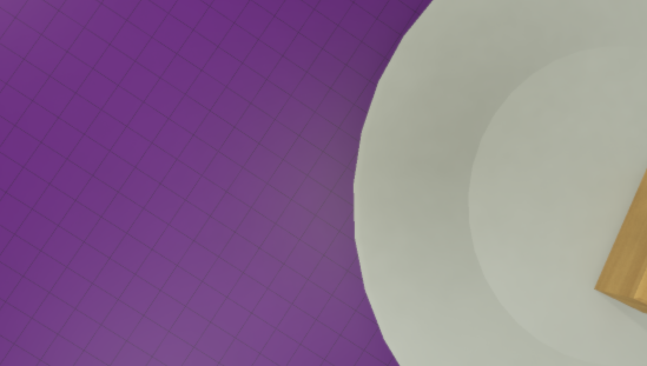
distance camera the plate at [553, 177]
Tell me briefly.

That's 27.2 cm.

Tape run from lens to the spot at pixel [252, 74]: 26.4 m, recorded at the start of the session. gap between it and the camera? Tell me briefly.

I think there's been a mix-up: it looks like 26.4 cm, not 26.4 m.

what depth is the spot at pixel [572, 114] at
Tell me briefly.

Its depth is about 27.5 cm.

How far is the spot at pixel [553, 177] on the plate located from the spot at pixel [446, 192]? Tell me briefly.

They're about 5.2 cm apart.

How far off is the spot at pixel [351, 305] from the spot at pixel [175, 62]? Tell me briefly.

13.3 cm or so.

